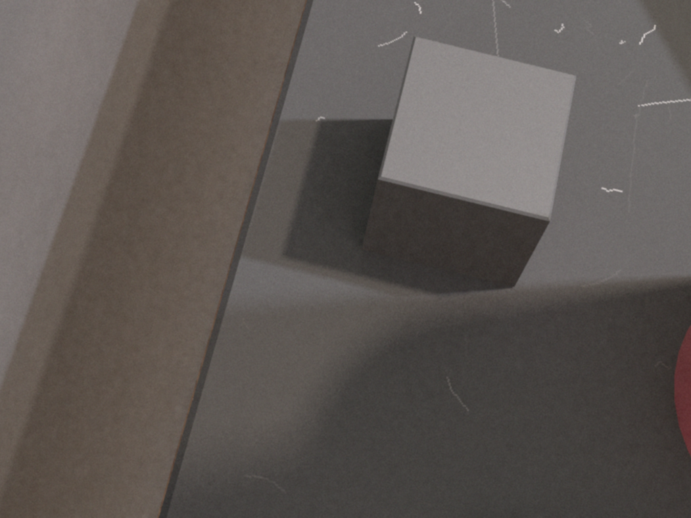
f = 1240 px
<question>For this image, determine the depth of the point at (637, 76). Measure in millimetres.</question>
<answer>Approximately 351 millimeters</answer>
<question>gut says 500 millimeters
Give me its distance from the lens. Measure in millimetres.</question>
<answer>Approximately 351 millimeters</answer>
